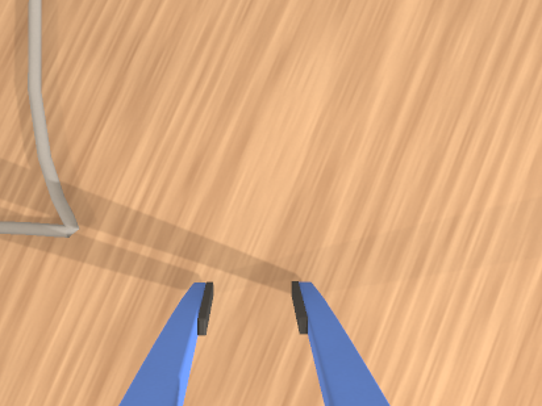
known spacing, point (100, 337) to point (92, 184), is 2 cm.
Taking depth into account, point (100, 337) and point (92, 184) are 2 cm apart.
